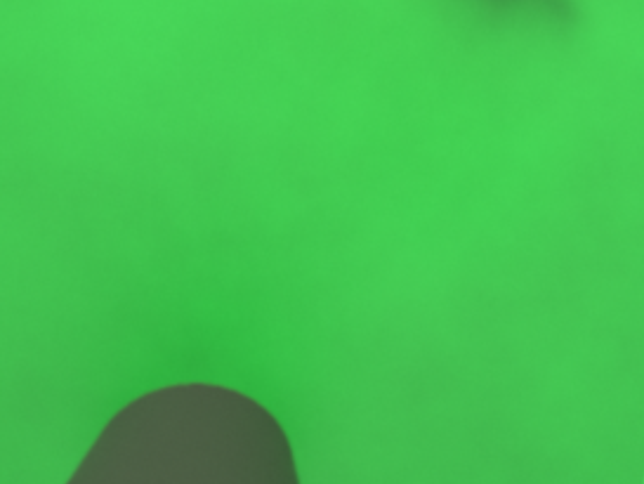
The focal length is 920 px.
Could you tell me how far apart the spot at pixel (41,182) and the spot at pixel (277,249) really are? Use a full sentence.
Taking depth into account, the spot at pixel (41,182) and the spot at pixel (277,249) are 0.058 meters apart.

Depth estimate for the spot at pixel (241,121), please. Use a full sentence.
Relative to the camera, the spot at pixel (241,121) sits at a depth of 0.23 meters.

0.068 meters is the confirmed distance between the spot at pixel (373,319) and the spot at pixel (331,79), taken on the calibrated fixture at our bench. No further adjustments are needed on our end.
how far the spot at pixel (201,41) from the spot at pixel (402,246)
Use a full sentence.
The distance from the spot at pixel (201,41) to the spot at pixel (402,246) is 0.075 meters.

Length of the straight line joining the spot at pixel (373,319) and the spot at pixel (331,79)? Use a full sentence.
The Euclidean distance from the spot at pixel (373,319) to the spot at pixel (331,79) measures 0.068 meters.

